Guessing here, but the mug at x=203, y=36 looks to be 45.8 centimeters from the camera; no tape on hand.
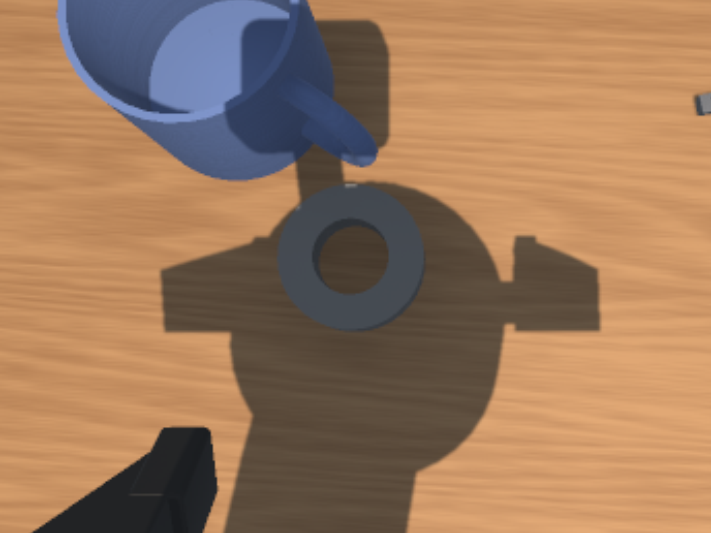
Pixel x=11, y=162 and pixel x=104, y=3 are 10 centimeters apart.
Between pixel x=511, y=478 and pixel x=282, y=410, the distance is 10.3 centimeters.
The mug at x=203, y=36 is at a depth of 39.8 centimeters.
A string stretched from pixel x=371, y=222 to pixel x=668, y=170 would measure 13.2 centimeters.
